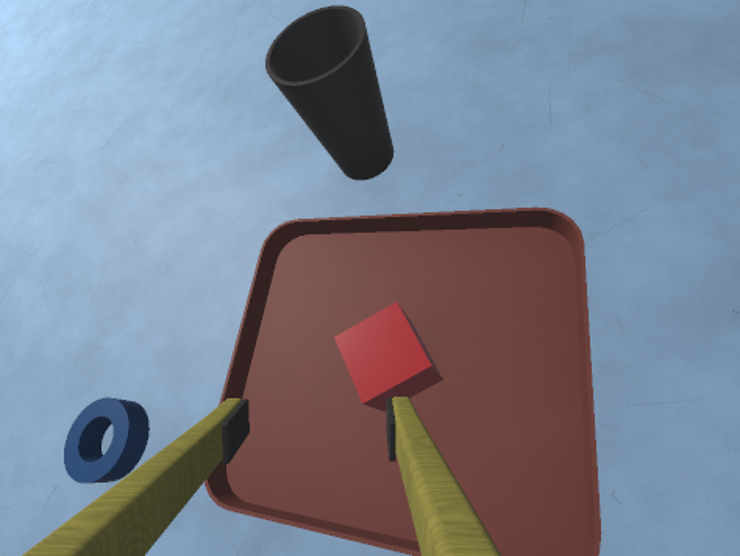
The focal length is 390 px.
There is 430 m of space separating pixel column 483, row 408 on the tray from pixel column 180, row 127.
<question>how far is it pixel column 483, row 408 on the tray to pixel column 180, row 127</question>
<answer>430 m can't be right. It looks like about 432mm.</answer>
